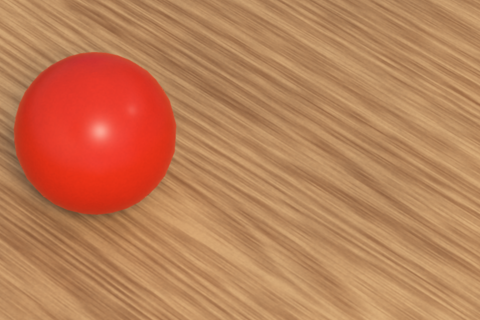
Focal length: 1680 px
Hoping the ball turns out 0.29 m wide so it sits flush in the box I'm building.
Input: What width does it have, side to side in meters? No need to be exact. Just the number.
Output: 0.04
